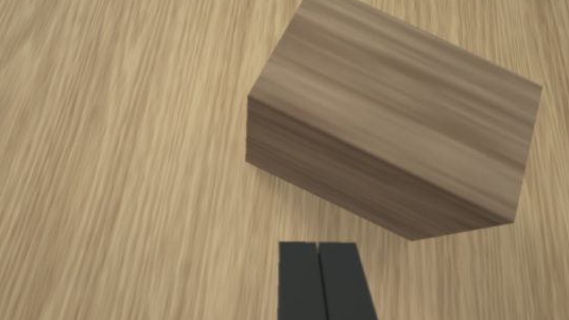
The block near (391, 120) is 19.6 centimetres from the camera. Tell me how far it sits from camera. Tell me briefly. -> It's 19.6 centimetres.
